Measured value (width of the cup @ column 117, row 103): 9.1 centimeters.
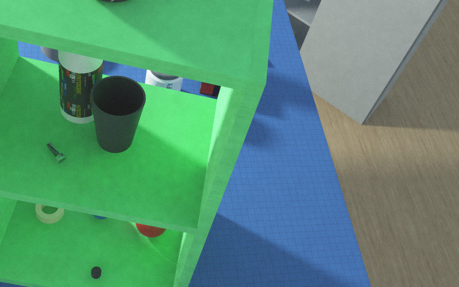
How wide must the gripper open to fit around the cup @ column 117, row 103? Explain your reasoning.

Real size = 9.1 cm (your figure)
So the width is 9.1 cm.
